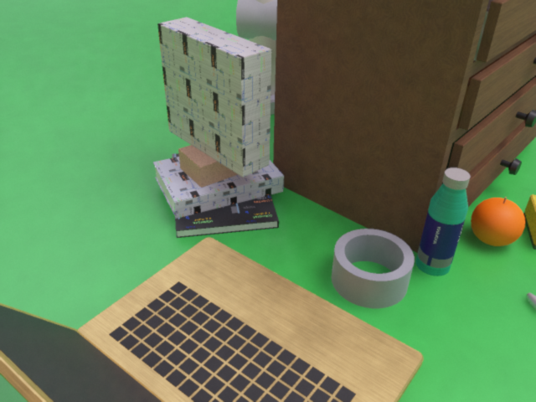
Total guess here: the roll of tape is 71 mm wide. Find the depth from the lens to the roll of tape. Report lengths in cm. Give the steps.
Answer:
Physical size: about 9.4 cm
Edges: (334, 261), (409, 276)
Size in pixels = sqrt((409 - 334)^2 + (276 - 261)^2) = 76 px
Focal length: about 510 px
Depth = focal length * physical size / size in pixels = 510 * 9.4 / 76 = 63.1 cm
